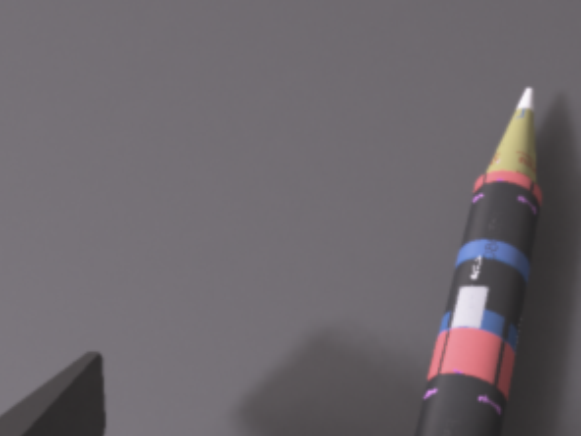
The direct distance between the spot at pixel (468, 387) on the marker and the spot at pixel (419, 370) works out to 2.4 centimeters.
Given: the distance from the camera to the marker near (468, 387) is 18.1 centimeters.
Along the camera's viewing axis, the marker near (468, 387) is 18.1 centimeters out.
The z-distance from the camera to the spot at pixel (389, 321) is 21.5 centimeters.
